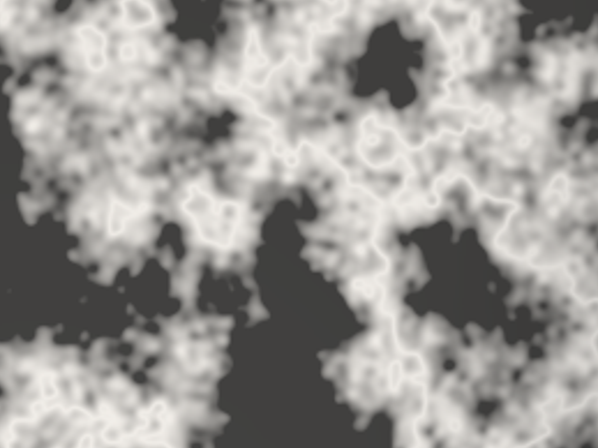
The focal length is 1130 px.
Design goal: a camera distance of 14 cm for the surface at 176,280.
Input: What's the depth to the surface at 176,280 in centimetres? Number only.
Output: 17
